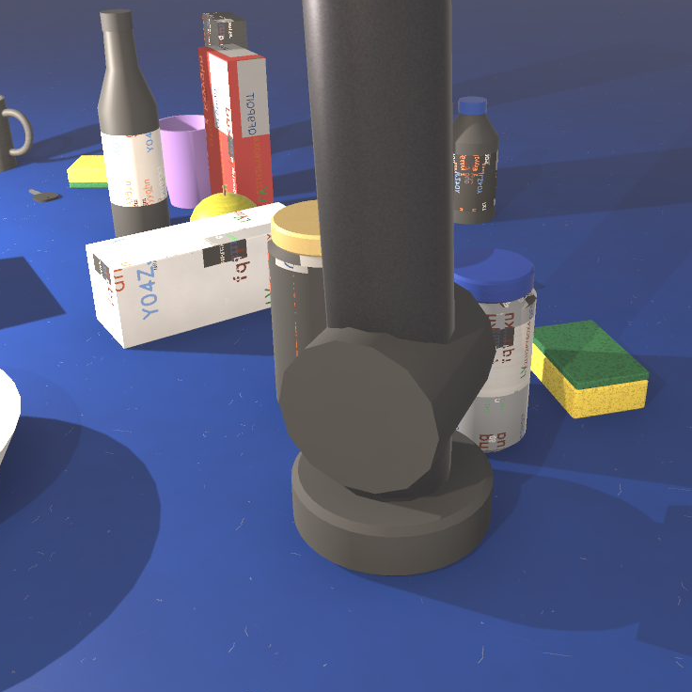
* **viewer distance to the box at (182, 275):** 761 mm.
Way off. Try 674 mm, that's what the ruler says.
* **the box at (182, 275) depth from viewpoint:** 674 mm.
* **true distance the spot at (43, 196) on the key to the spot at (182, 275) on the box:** 379 mm.
